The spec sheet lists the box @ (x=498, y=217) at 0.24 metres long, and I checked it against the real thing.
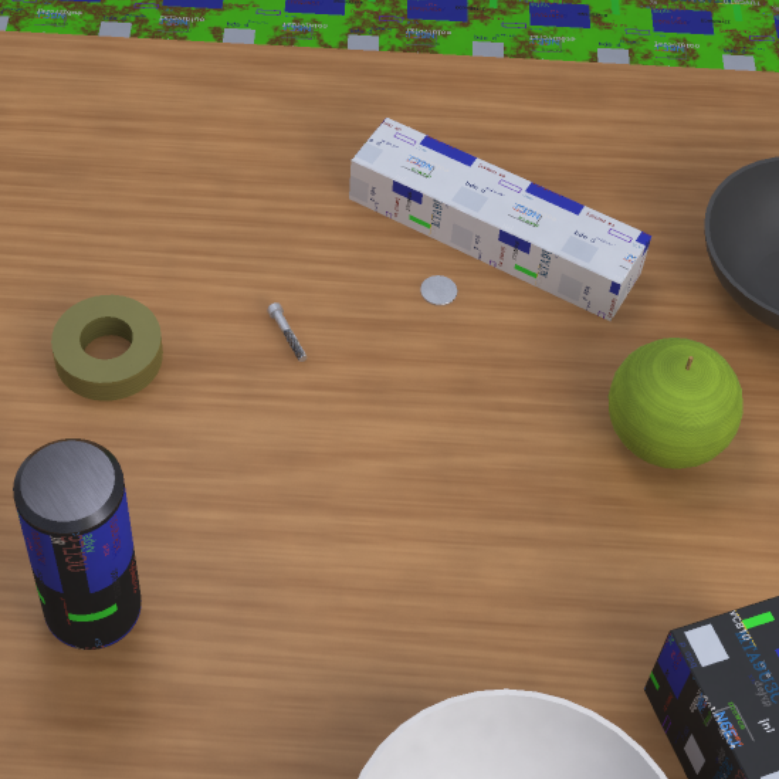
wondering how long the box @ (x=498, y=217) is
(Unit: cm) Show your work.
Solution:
True span ≈ 24.0 cm (given)
There's nothing to calculate: the length is 24.0 cm.
